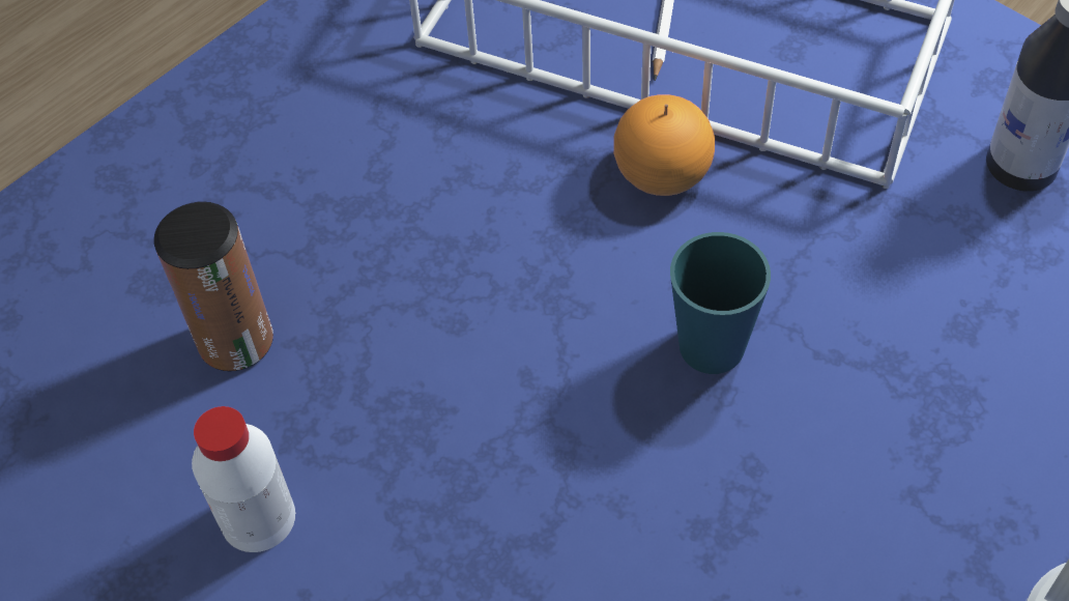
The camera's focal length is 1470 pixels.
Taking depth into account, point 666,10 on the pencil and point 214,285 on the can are 47 cm apart.
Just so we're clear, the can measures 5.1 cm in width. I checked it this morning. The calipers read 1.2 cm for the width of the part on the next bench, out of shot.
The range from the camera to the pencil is 122.1 cm.
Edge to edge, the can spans 5.1 cm.
